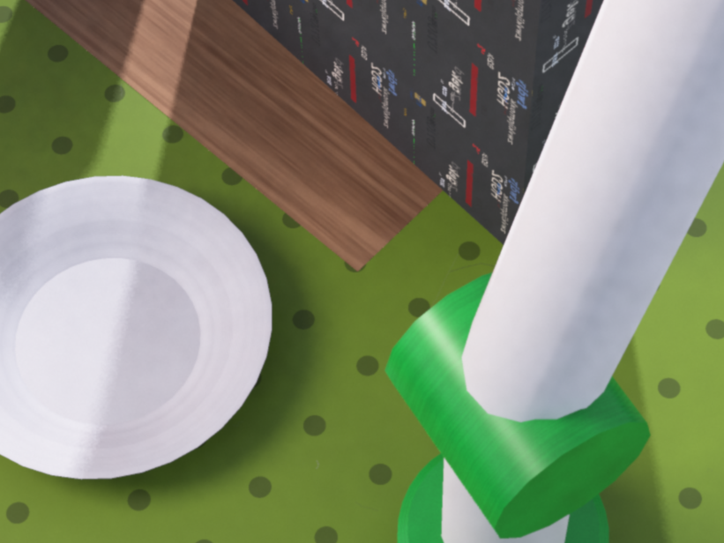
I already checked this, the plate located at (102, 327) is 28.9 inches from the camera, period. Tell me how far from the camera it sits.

28.9 inches.

